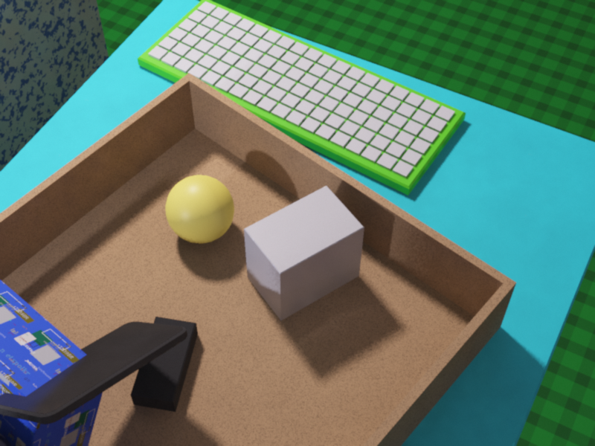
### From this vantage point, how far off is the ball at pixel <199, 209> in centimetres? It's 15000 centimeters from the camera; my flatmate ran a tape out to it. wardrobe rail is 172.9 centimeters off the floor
About 85.3 centimeters, going by the photo. Is 15000 centimeters a typo?

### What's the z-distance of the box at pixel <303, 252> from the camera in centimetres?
79.8 centimeters.

